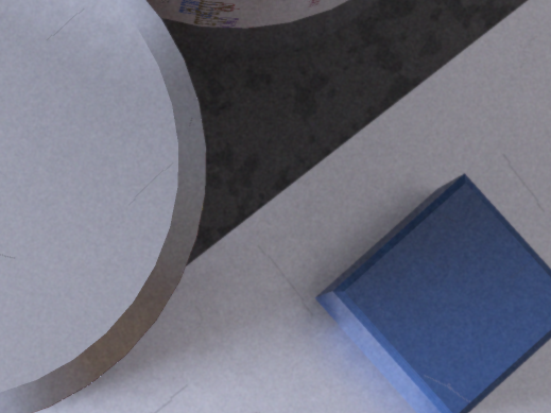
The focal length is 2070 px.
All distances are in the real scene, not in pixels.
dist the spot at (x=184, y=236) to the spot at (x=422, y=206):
0.1m
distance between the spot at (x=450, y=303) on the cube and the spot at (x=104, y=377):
0.07m
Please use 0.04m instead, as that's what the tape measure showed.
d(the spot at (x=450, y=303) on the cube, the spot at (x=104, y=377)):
0.04m
